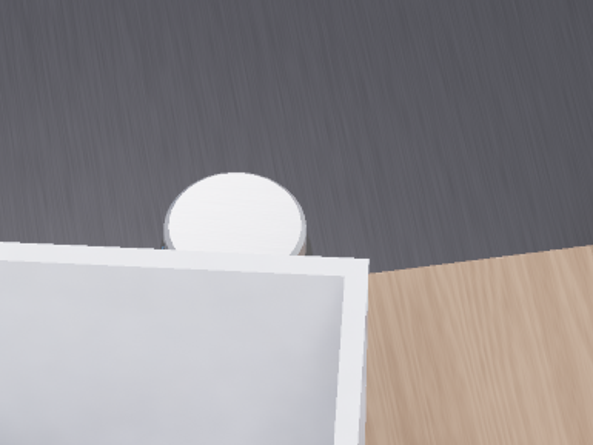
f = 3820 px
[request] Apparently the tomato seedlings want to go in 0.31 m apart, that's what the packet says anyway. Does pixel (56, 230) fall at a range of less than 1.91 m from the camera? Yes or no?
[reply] No
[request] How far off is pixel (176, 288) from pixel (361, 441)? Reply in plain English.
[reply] Close to 0.09 m.
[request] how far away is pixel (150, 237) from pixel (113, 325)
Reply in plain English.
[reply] approx 1.01 m
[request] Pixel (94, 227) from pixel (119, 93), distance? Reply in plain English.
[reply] Around 0.11 m, point to point.
